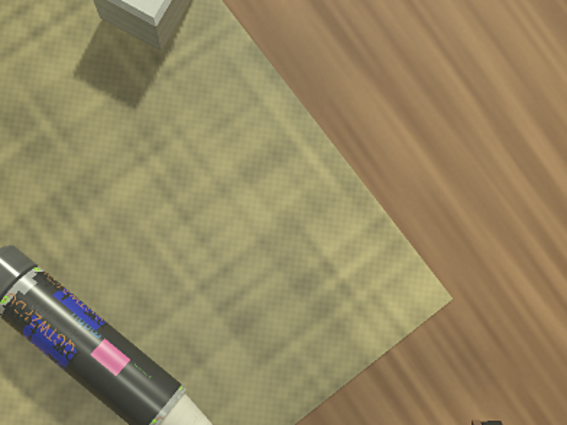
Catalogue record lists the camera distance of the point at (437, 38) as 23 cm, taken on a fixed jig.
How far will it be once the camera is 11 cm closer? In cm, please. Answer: 12
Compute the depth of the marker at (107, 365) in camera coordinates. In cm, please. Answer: 18.9
